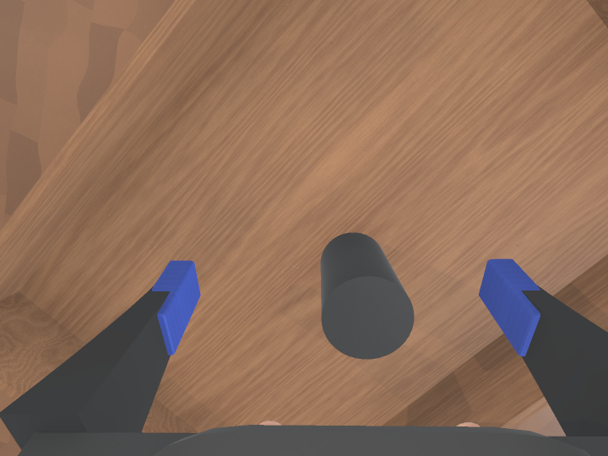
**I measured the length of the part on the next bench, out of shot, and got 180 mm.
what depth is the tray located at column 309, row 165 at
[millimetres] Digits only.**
146

